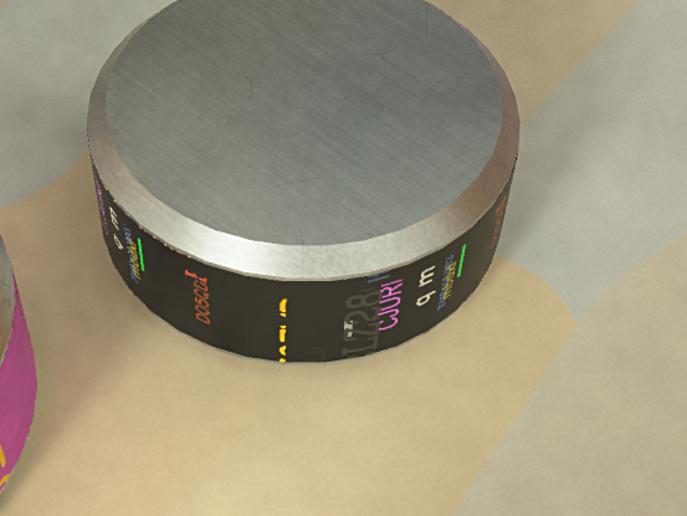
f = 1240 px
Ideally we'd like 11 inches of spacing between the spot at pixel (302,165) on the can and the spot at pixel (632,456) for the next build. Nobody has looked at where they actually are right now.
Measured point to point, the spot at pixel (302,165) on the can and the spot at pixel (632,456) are 3 inches apart.
